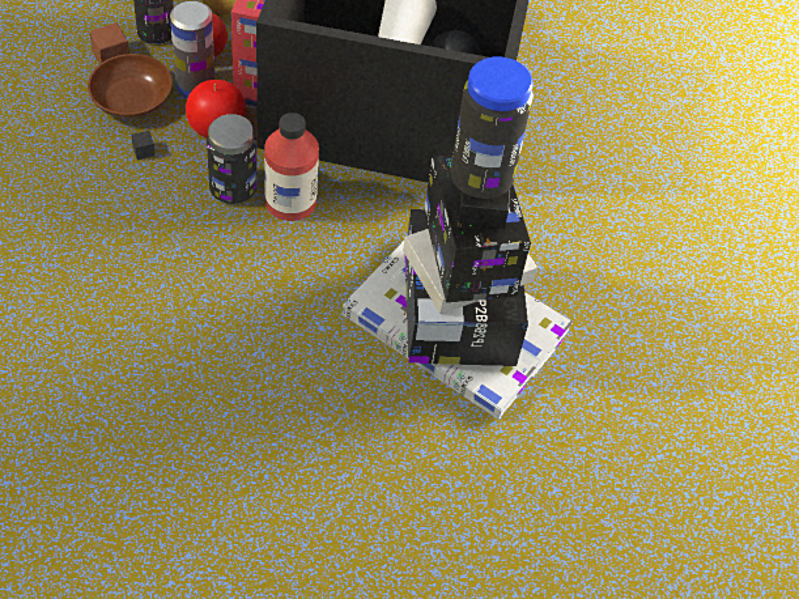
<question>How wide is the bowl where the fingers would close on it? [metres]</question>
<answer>0.11</answer>
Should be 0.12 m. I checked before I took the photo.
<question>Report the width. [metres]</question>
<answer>0.12</answer>
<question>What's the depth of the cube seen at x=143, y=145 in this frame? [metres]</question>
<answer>1.82</answer>
